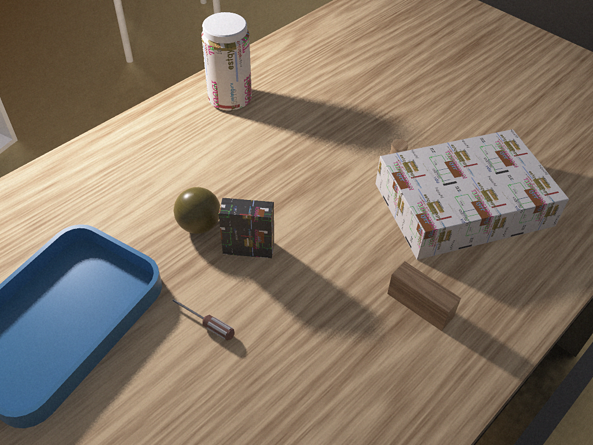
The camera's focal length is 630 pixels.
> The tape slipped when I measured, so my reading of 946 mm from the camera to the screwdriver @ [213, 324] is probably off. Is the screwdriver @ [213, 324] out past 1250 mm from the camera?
no
